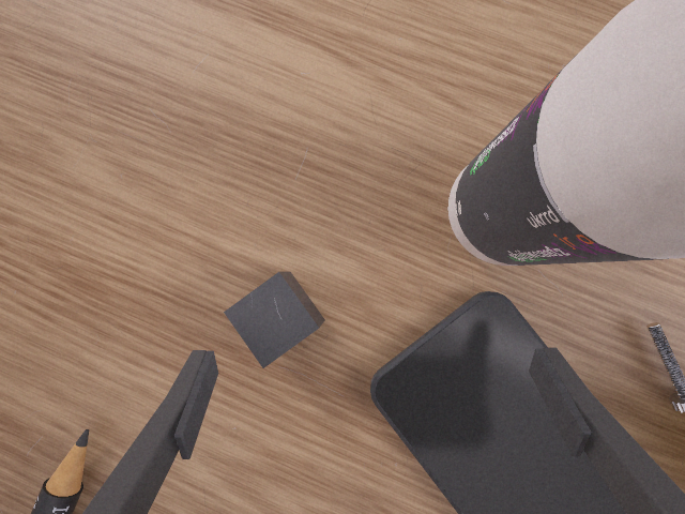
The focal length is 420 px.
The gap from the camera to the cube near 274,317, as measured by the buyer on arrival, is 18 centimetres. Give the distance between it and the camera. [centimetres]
18
